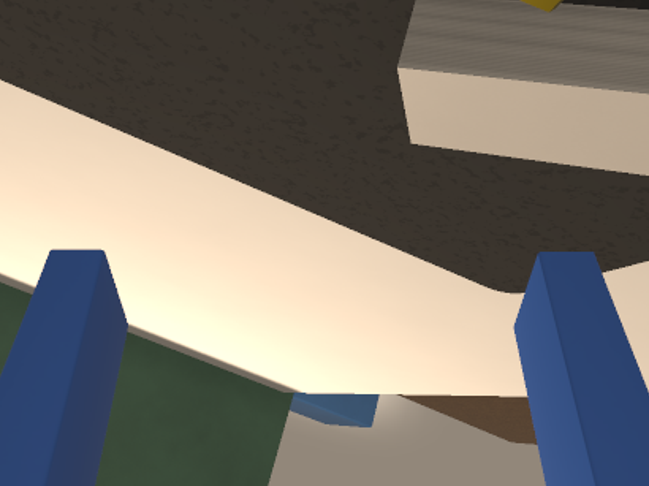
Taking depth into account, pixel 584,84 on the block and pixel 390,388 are 523 millimeters apart.
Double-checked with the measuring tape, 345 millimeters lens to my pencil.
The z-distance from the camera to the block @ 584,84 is 168 millimeters.
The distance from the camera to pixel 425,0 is 186 millimeters.
